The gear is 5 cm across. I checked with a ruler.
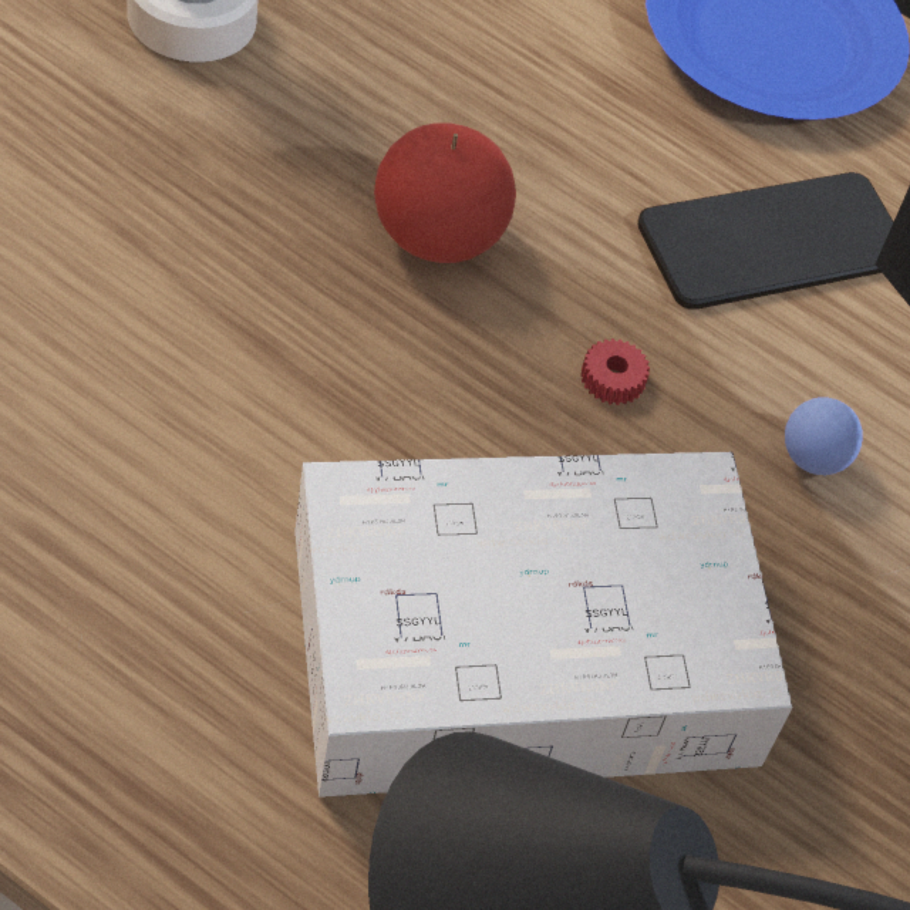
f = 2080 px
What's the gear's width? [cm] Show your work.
Physical size = 5.0 cm (as stated)
No estimate is needed, so the answer is 5.0 cm.
